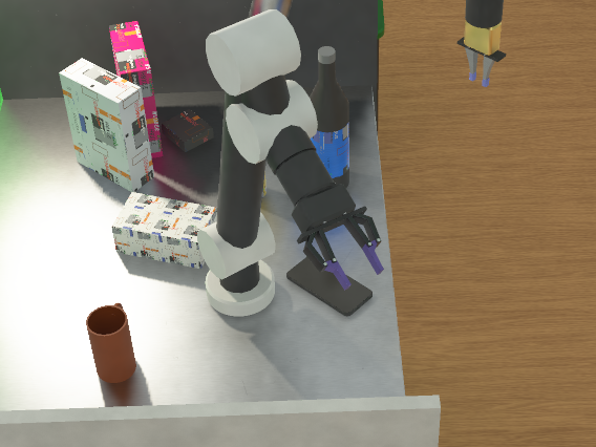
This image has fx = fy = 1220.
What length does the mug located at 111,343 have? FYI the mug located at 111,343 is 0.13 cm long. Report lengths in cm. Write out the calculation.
0.13 cm can't be right, so I'll go by the picture.
Depth ≈ 195.2 cm
Edge pixels: (103, 306), (120, 381)
Size in the image = √((120 - 103)² + (381 - 306)²) = 77 px
Real size = depth · size in the image / focal length = 195.2 · 77 / 1220 = 12.3 cm
